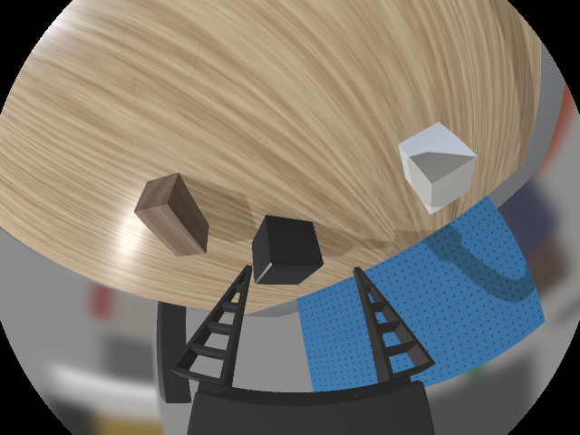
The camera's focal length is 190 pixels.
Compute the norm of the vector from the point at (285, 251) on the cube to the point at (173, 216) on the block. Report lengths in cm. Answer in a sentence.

The straight-line distance between the point at (285, 251) on the cube and the point at (173, 216) on the block is 9 cm.

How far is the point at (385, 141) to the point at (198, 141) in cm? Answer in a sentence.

The 3D distance between the point at (385, 141) and the point at (198, 141) comes to 13 cm.

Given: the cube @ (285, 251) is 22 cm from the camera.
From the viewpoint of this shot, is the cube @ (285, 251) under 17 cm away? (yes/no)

no

